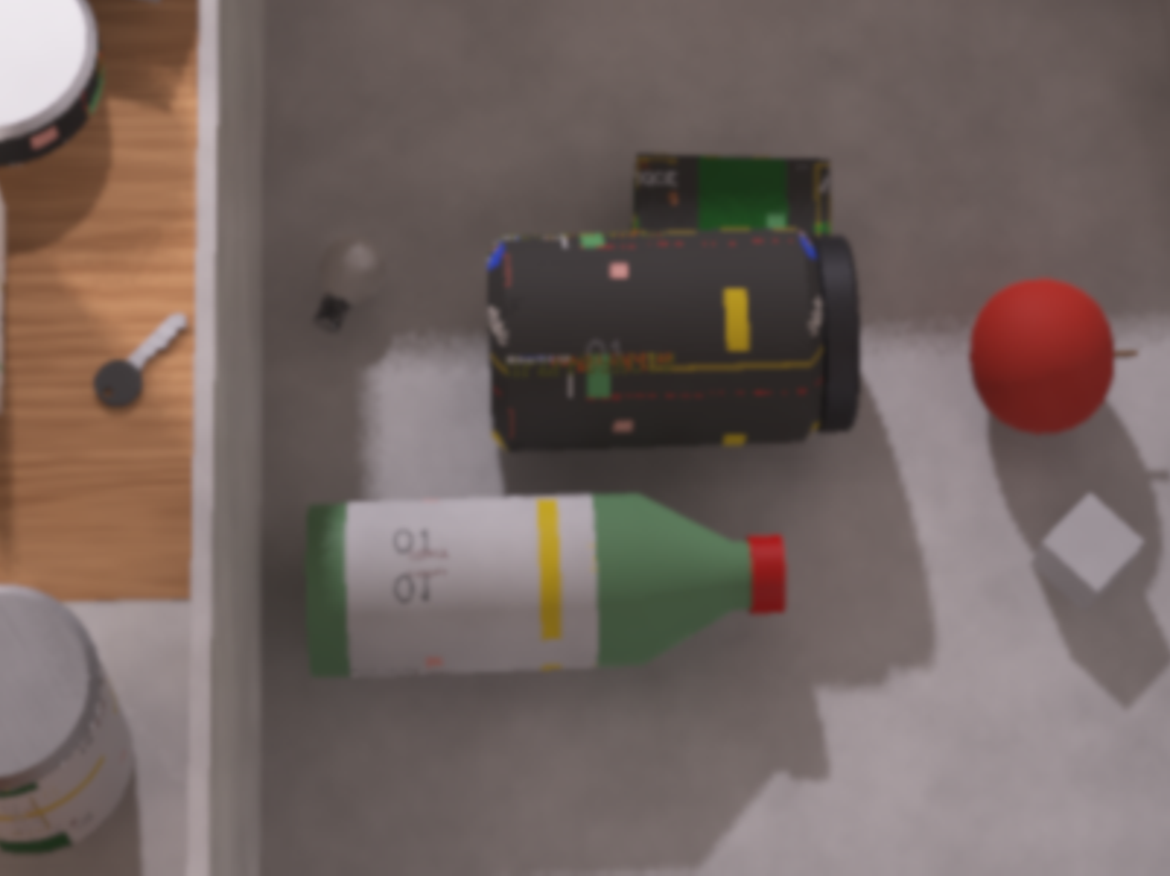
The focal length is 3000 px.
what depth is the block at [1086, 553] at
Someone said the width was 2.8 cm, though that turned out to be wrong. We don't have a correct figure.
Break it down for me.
Real size ~ 3.6 cm
Opposite edges: (1054, 585), (1118, 521)
Apparent size = sqrt((1118 - 1054)**2 + (585 - 521)**2) = 91 px
Depth = focal length * real size / apparent size = 3000 * 3.6 / 91 = 118.7 cm
